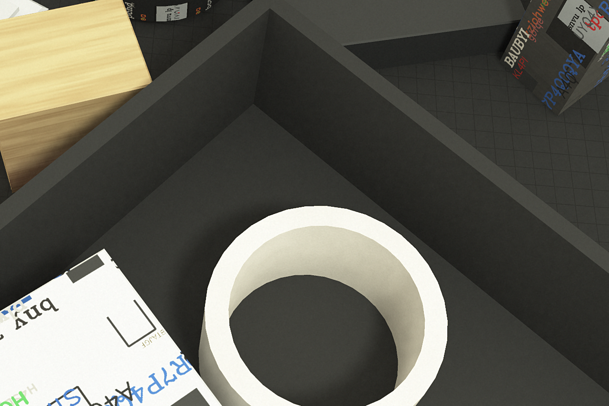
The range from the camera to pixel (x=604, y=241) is 19.2 inches.
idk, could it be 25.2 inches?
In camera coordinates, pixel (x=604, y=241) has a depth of 19.2 inches.
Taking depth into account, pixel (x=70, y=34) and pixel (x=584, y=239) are 8.8 inches apart.
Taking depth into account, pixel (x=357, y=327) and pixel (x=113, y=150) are 5.1 inches apart.
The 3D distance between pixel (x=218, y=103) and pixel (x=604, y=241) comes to 7.6 inches.
